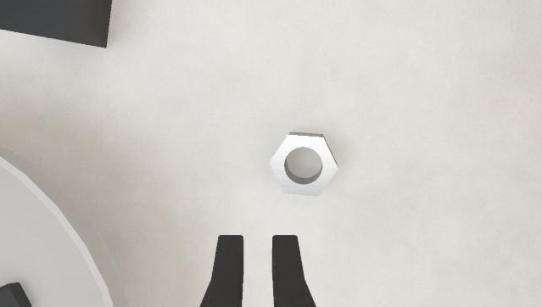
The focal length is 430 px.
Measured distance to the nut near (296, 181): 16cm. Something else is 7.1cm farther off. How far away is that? That comes to 23.1cm.
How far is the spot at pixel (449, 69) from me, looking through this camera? In camera coordinates, the spot at pixel (449, 69) has a depth of 15.7cm.
